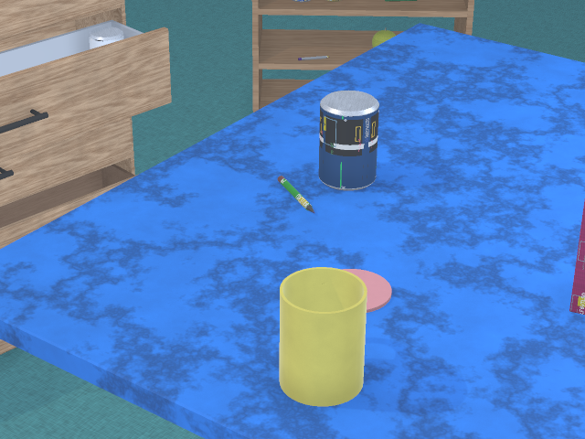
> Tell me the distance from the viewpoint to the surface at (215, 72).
151.6 inches
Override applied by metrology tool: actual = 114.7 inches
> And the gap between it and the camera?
114.7 inches
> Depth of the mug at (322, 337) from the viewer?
34.4 inches
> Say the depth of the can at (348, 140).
46.1 inches
